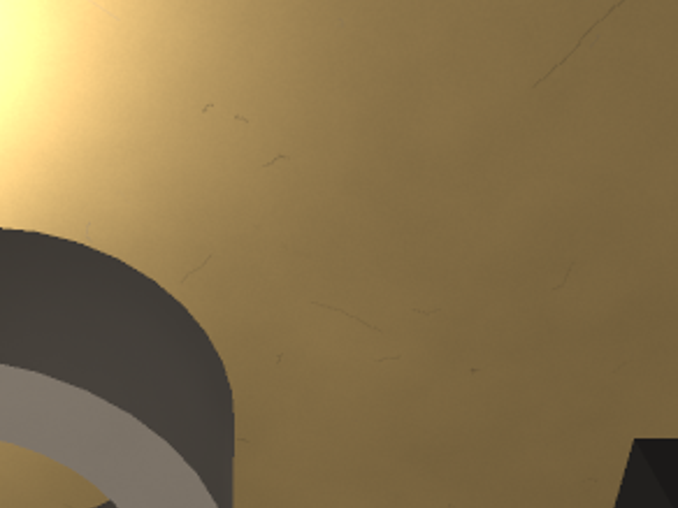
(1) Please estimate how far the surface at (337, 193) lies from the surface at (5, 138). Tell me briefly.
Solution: That's roughly 0.074 m.
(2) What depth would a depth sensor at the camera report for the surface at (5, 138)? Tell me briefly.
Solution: Approximately 0.195 m.
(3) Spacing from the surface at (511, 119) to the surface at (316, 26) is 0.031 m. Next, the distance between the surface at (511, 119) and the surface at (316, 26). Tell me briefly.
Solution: The stated value is 0.031 m.
